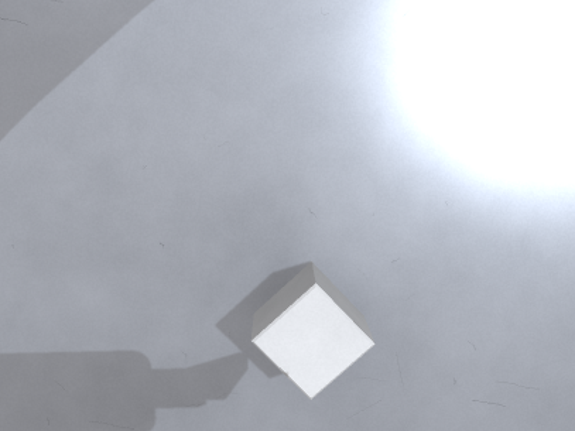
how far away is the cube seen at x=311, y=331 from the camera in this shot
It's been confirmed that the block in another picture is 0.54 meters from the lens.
Approximately 0.208 meters.
